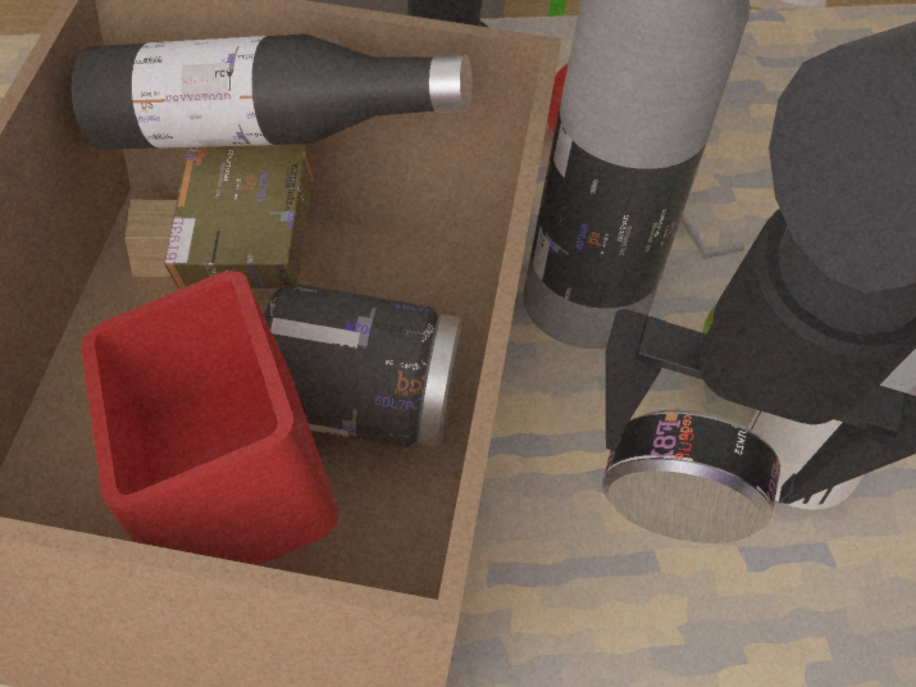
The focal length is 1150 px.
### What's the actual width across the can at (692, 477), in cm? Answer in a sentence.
The physical width of the can at (692, 477) comes out to 8.1cm.

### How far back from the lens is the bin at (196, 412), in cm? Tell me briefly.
The depth at the bin at (196, 412) is 64.9cm.

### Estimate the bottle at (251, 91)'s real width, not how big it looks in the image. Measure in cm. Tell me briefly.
The bottle at (251, 91) measures 5.8cm across.

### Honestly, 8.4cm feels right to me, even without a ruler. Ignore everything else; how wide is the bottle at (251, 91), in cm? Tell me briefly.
Width-wise, the bottle at (251, 91) comes in at 5.8cm.

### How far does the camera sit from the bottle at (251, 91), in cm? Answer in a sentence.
The distance from the camera to the bottle at (251, 91) is 64.4cm.

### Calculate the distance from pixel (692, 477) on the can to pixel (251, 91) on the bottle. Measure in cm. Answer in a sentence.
In the real scene, pixel (692, 477) on the can and pixel (251, 91) on the bottle are separated by 32.4cm, point to point.

